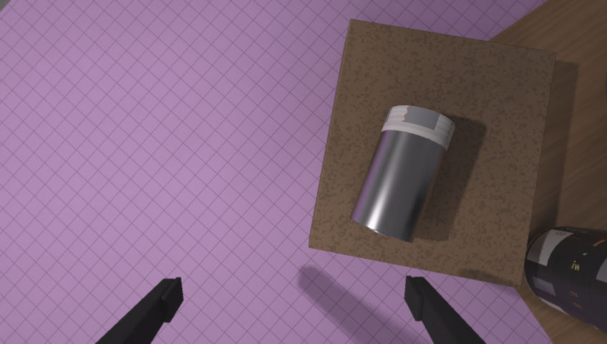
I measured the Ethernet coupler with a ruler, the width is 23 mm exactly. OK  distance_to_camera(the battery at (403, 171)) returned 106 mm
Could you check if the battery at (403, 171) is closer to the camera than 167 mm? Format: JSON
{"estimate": true}
